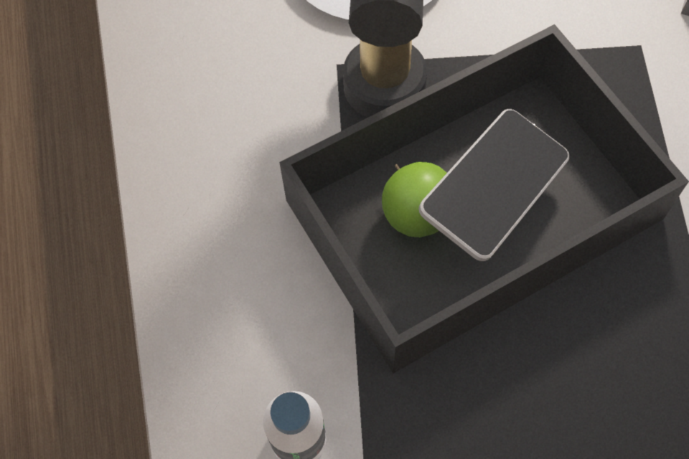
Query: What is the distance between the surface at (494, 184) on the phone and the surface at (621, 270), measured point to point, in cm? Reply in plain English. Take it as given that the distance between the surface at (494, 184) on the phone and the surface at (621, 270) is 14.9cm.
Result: The segment joining the surface at (494, 184) on the phone and the surface at (621, 270) has a length of 14.9cm.
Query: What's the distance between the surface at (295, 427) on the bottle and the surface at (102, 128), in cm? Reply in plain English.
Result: The straight-line distance between the surface at (295, 427) on the bottle and the surface at (102, 128) is 94cm.
